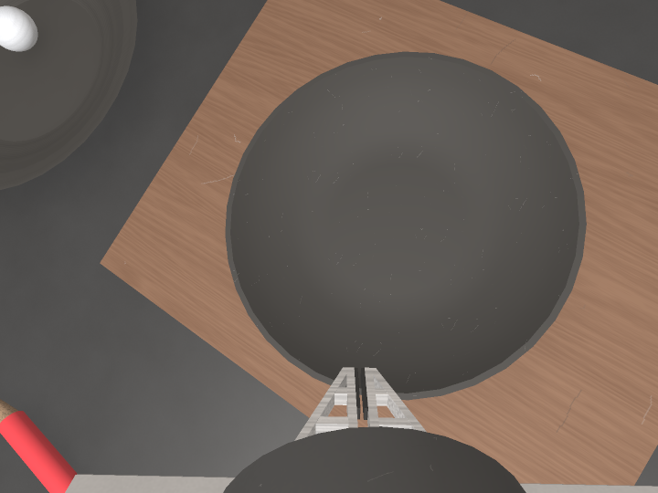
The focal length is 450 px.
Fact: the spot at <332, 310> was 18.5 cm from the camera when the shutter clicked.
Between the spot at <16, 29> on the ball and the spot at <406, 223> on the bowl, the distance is 22.6 cm.
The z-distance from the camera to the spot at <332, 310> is 18.5 cm.
